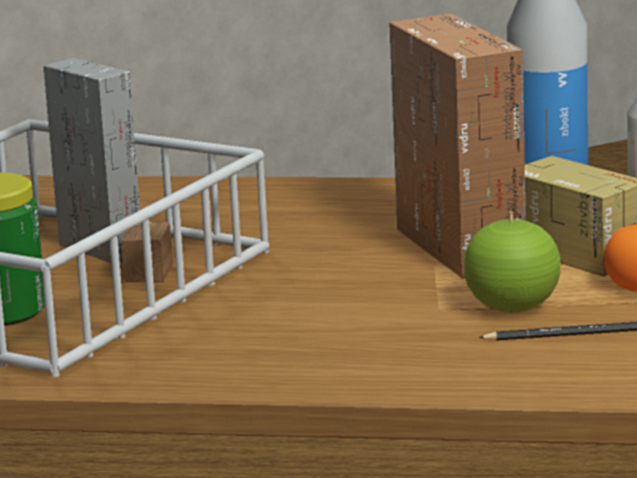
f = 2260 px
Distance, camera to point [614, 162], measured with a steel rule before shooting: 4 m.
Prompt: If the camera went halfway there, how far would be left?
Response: 2 m

